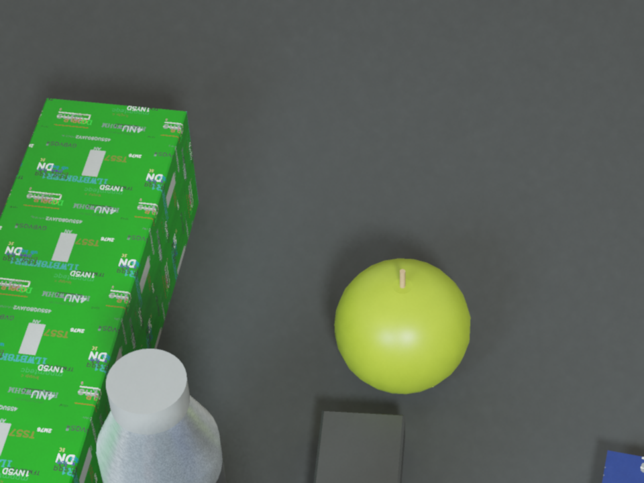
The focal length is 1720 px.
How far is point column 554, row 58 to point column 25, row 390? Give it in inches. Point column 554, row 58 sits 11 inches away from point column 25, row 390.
11 inches

